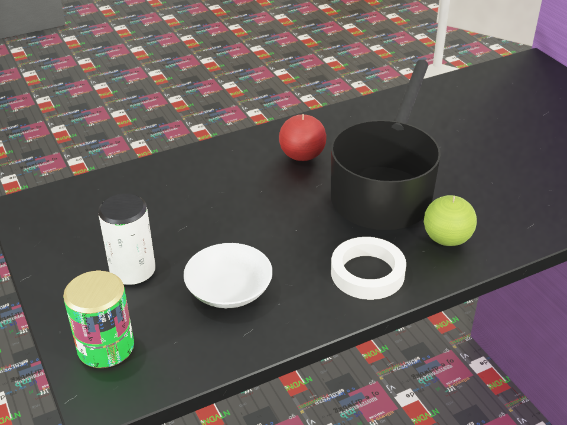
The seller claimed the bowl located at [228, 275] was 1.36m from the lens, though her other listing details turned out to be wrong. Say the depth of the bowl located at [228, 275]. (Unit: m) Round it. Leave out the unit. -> 1.16
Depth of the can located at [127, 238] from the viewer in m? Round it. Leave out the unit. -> 1.09
